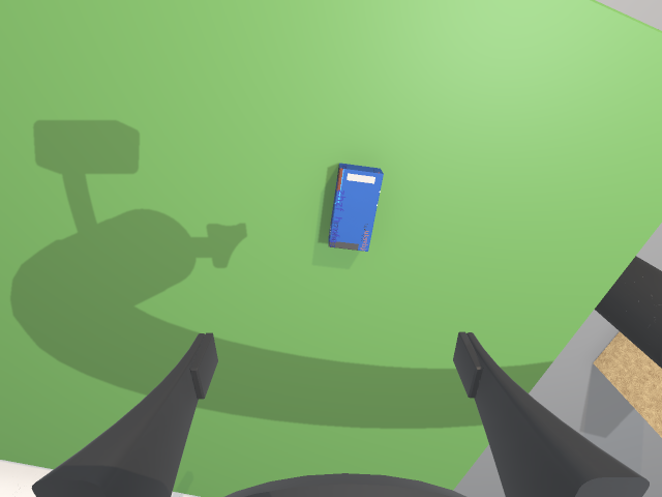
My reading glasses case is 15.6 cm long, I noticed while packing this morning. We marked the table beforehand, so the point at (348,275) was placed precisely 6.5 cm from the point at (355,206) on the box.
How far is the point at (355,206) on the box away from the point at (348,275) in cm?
6.5 cm.
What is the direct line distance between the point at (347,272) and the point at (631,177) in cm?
~21 cm.
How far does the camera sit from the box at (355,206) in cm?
~24.3 cm.
